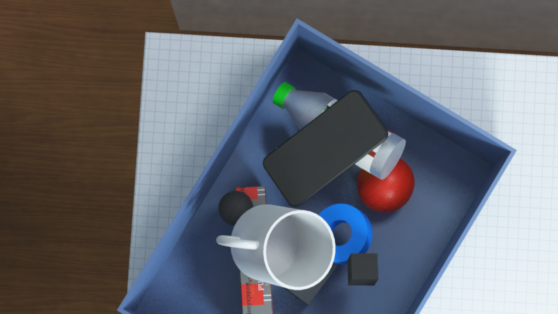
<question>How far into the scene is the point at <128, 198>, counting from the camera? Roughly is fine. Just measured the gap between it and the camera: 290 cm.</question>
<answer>290 cm.</answer>
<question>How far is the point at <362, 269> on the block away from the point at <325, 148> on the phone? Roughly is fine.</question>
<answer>15 cm.</answer>
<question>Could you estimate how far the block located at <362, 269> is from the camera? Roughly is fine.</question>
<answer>202 cm.</answer>
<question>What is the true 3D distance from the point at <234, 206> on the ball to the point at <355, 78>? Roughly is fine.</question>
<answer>25 cm.</answer>
